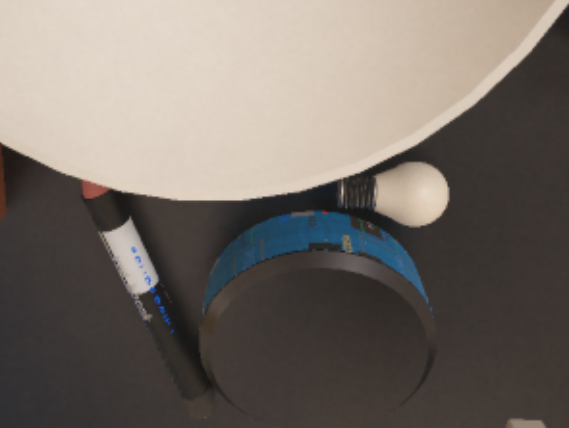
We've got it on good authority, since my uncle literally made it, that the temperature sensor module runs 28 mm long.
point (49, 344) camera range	264 mm
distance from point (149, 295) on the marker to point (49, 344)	63 mm
